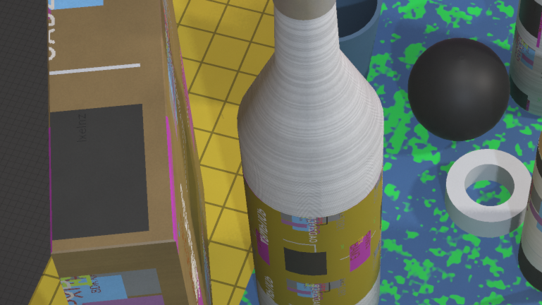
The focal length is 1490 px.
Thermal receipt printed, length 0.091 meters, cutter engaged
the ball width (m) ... 0.065
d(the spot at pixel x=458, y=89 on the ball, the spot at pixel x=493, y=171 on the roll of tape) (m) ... 0.062
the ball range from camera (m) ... 0.937
